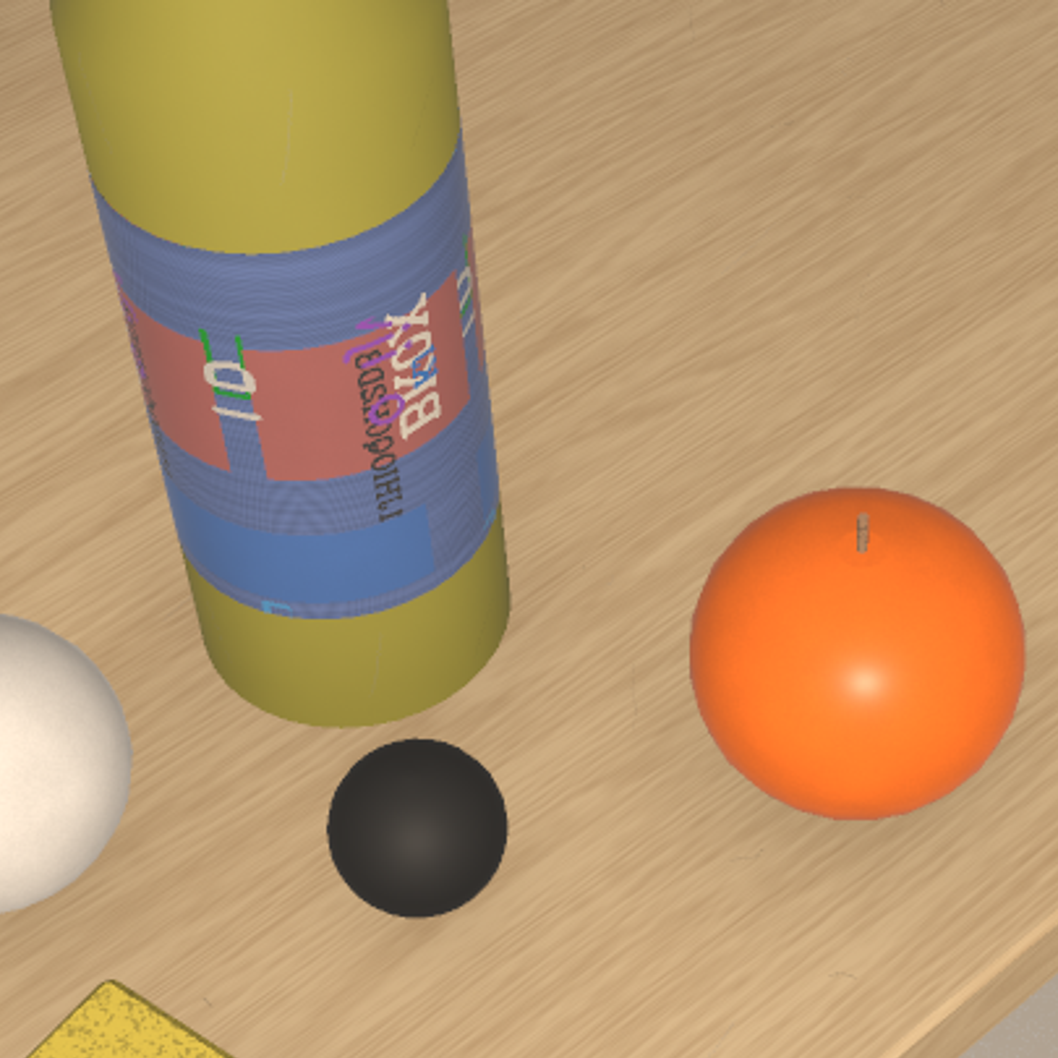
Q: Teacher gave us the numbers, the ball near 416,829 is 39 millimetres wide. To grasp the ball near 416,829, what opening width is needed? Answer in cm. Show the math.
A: Actual span = 3.9 cm (from the question)
So the width is 3.9 cm.
